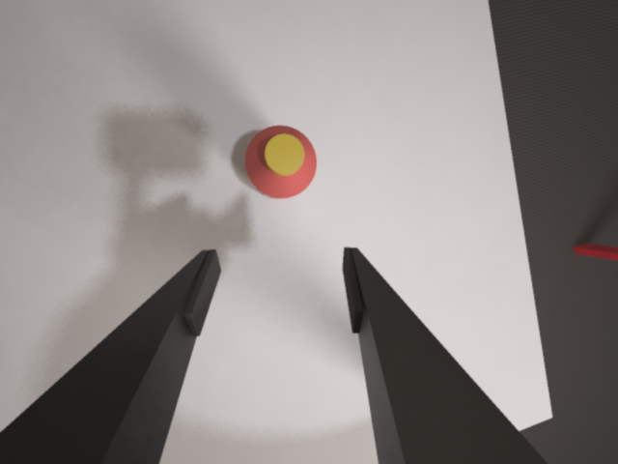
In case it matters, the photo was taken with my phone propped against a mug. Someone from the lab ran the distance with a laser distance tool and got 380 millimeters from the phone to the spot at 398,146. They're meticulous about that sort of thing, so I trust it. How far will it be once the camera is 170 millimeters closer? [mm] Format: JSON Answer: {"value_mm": 210}
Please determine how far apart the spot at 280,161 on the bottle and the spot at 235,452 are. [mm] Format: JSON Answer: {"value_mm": 399}
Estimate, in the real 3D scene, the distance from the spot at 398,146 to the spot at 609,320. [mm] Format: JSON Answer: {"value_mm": 1911}
